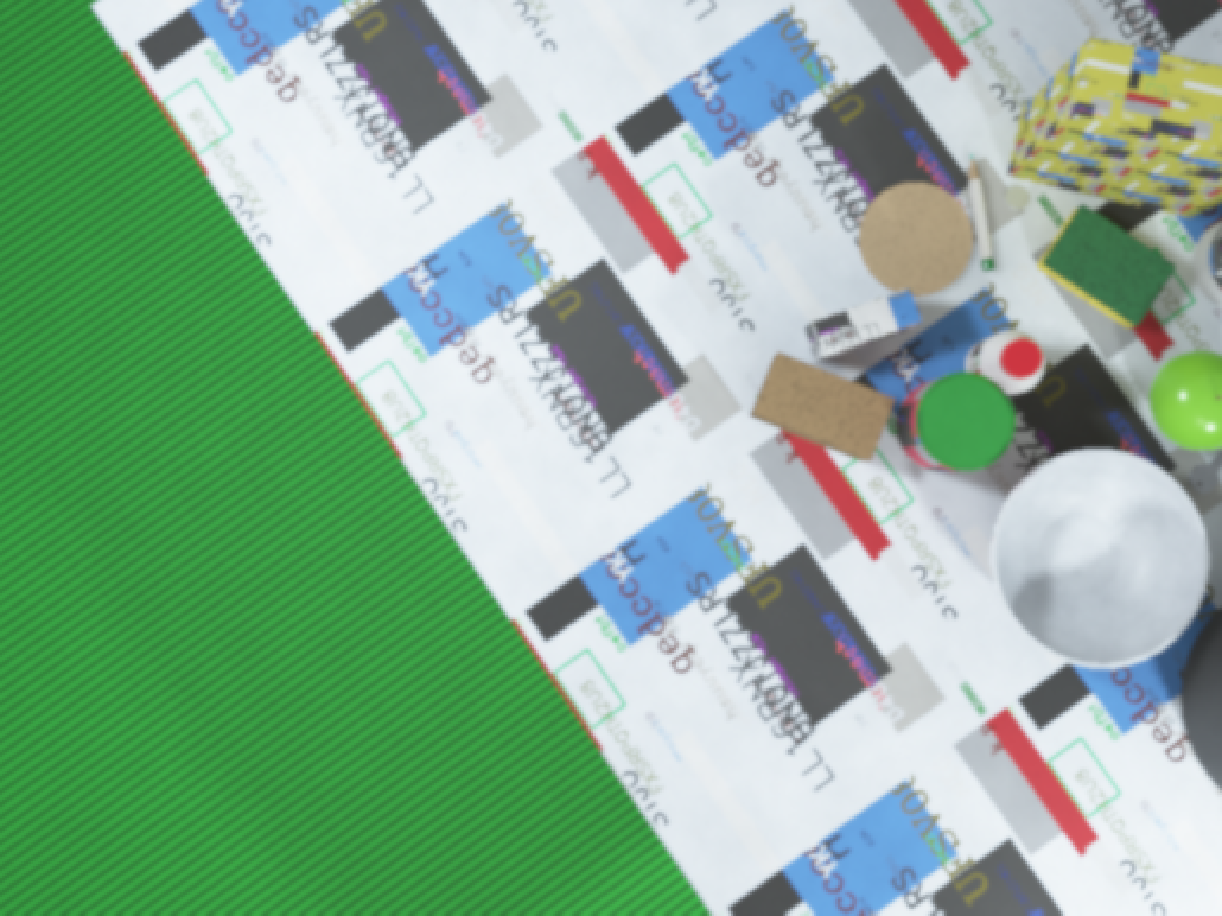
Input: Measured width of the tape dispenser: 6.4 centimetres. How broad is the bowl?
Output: 16 centimetres
